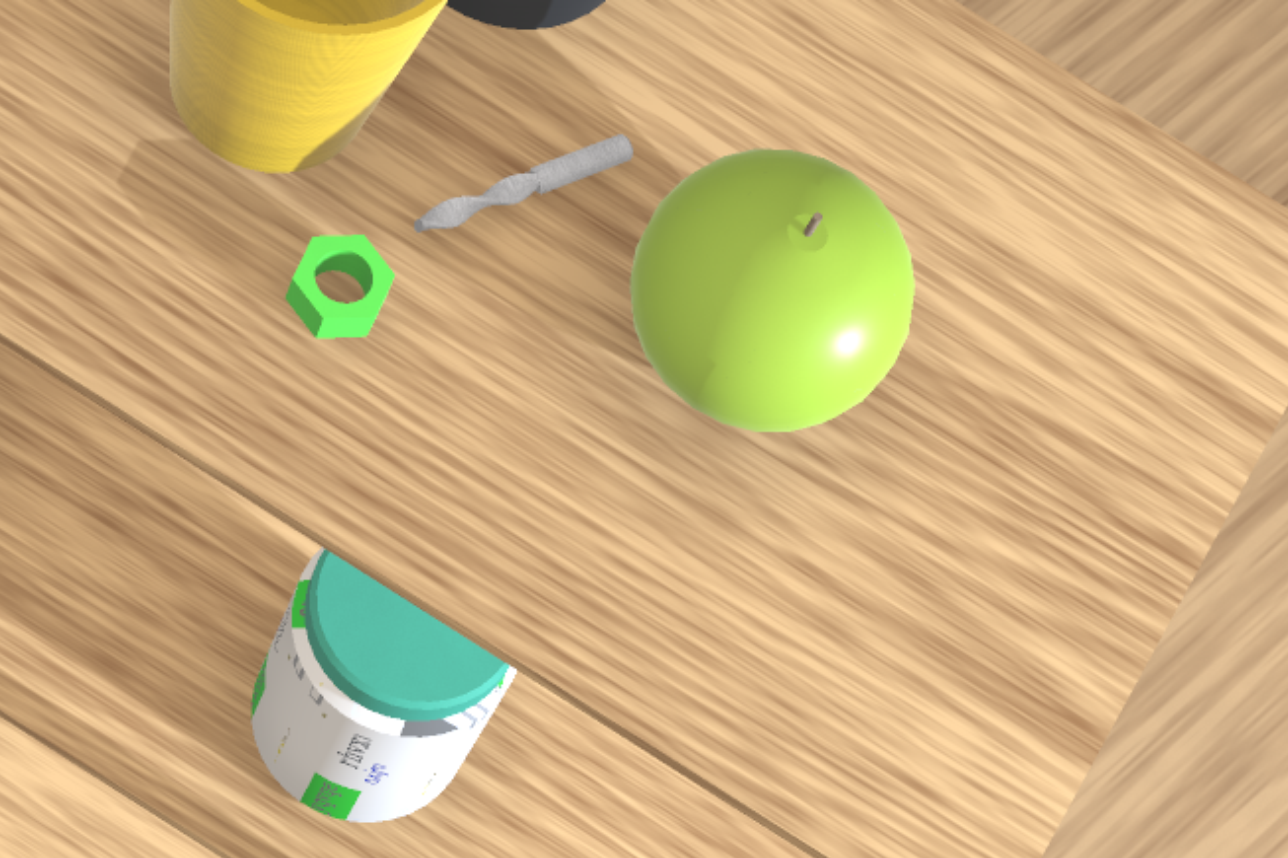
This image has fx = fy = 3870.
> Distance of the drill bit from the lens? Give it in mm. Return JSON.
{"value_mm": 1122}
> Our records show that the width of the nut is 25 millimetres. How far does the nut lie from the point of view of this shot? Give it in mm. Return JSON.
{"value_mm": 1101}
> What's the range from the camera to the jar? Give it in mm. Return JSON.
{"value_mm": 1232}
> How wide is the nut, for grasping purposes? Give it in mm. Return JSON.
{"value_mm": 25}
